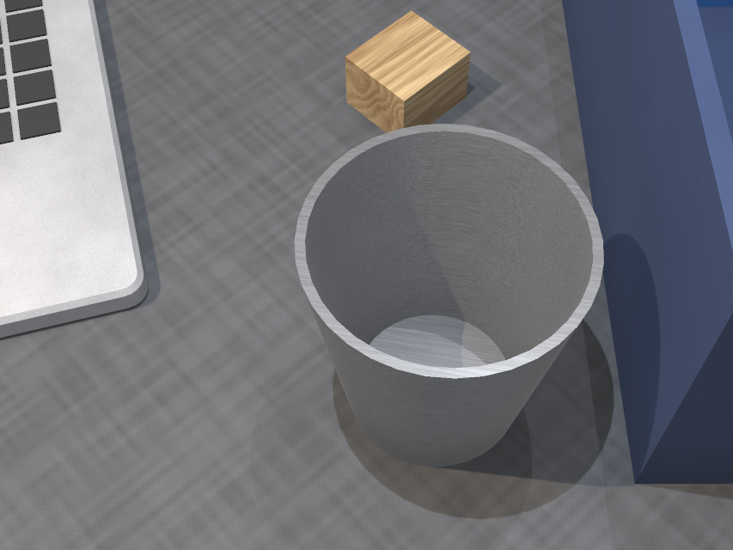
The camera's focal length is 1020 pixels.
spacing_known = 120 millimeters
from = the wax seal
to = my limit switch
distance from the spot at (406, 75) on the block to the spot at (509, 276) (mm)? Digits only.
109

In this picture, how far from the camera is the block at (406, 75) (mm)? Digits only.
405

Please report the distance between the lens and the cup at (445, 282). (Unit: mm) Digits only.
357

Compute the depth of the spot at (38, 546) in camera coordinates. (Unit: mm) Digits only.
330

